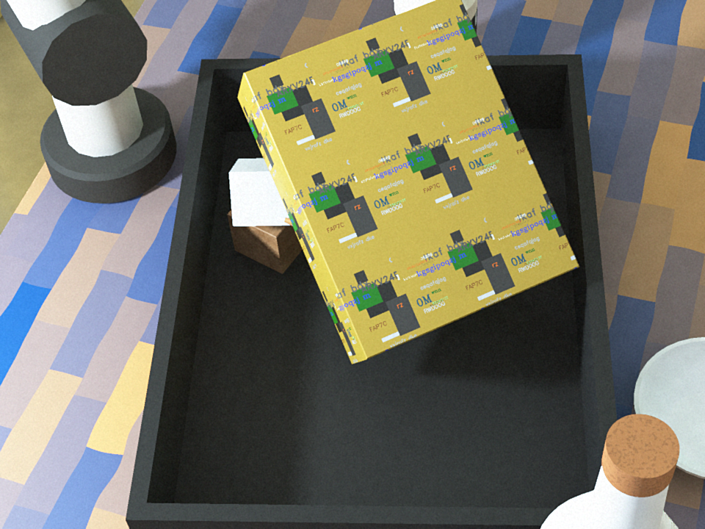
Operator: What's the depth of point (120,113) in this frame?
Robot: 97.3 centimetres.
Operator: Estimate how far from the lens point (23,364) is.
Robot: 92.4 centimetres.
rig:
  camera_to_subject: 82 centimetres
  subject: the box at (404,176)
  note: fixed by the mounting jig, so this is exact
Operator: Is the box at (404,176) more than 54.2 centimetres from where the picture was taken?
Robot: Yep.
